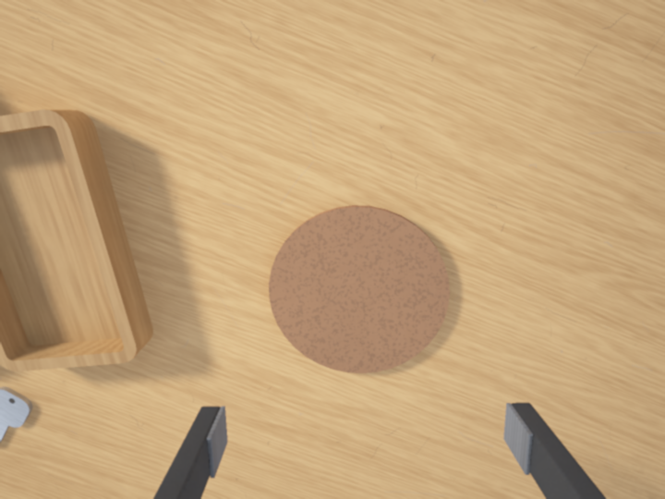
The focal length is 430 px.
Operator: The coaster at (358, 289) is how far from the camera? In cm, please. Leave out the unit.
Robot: 22.5
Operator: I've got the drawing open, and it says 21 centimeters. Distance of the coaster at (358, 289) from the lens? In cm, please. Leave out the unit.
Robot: 21
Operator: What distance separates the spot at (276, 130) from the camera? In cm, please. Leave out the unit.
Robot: 19.4
